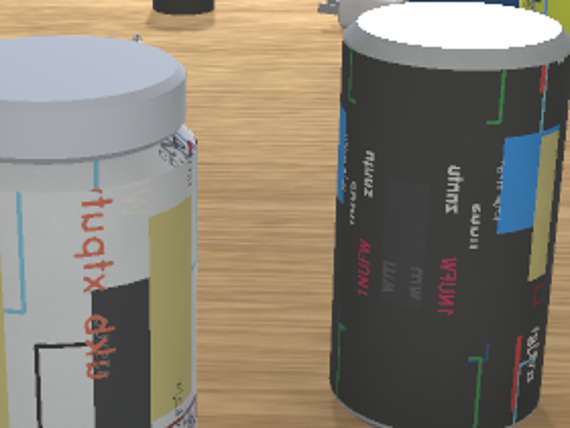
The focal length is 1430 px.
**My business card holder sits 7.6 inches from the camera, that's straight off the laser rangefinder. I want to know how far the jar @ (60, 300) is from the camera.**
13 inches

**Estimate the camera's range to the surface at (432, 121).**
15.7 inches

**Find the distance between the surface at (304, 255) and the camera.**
22.5 inches

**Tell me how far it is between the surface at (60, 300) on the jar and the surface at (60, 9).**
26.3 inches

